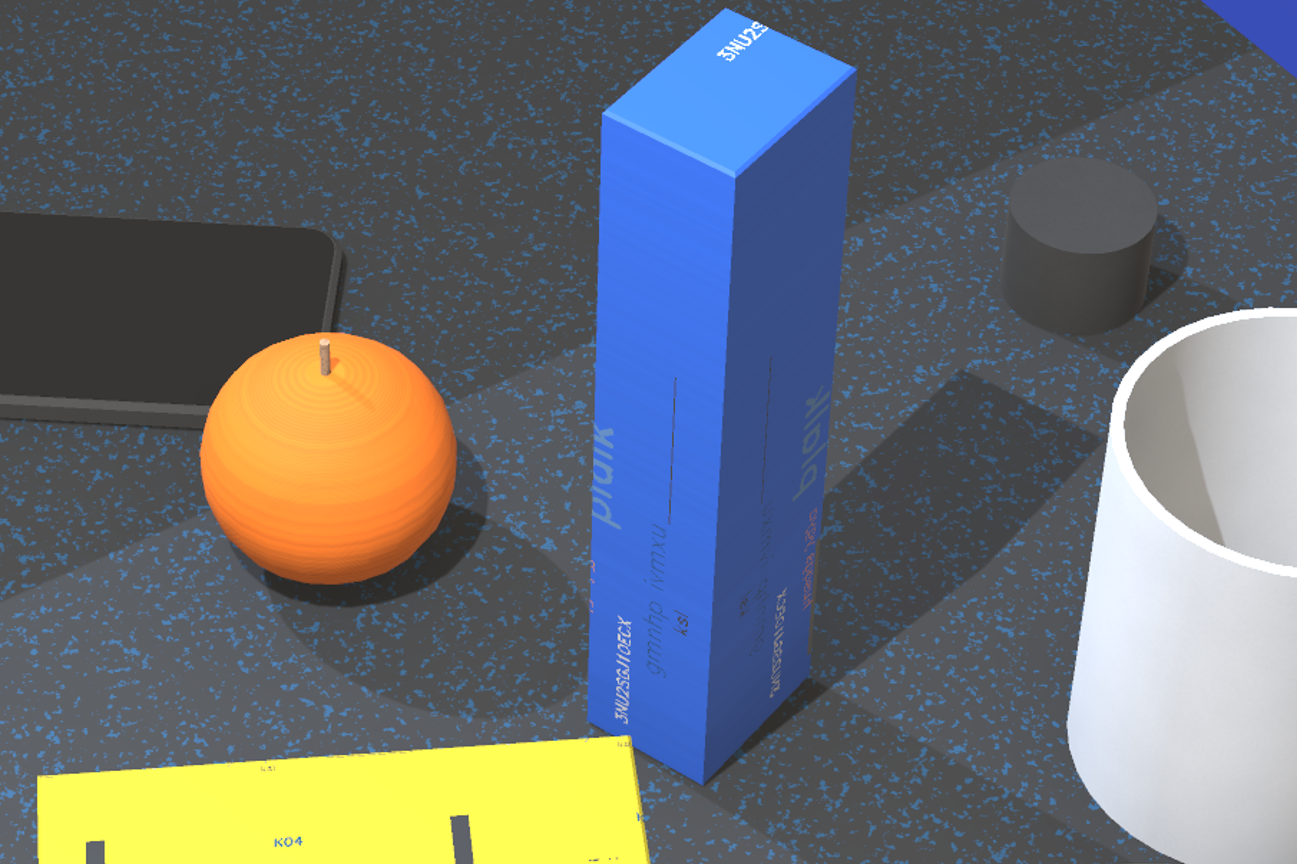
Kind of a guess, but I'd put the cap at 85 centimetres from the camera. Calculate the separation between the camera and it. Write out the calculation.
Actual size ≈ 3.9 cm
Opposite edges: (1005, 235), (1150, 256)
Apparent size = √((1150 − 1005)² + (256 − 235)²) = 147 px
Focal length ≈ 4160 px
Distance from the camera = focal length × actual size / apparent size = 4160 × 3.9 / 147 = 110.4 cm
